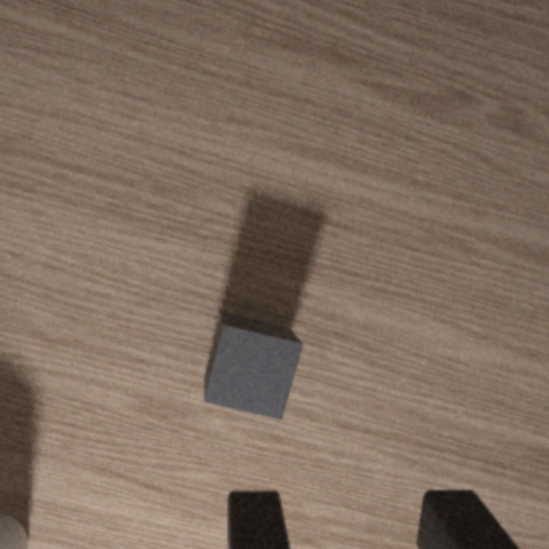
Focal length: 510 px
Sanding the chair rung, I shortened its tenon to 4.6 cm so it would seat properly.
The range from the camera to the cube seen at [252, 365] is 35 cm.
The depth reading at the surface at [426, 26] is 41 cm.
